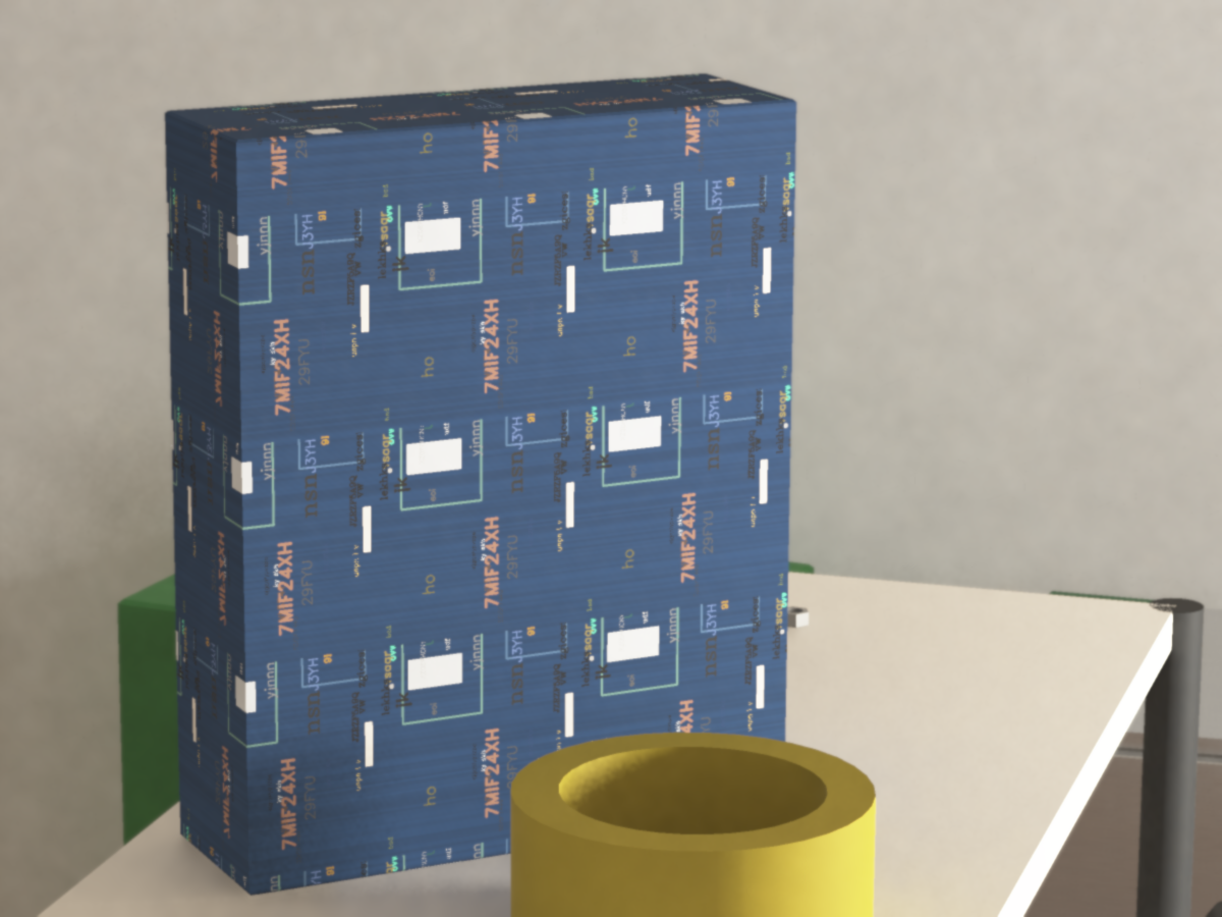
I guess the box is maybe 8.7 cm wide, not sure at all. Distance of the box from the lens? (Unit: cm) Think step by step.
Actual size: about 18.9 cm
Endpoints: (173, 491), (789, 477)
Size in the image = sqrt((789 - 173)^2 + (491 - 477)^2) = 616 px
Focal length: about 3940 px
Depth = focal length * actual size / size in the image = 3940 * 18.9 / 616 = 120.9 cm
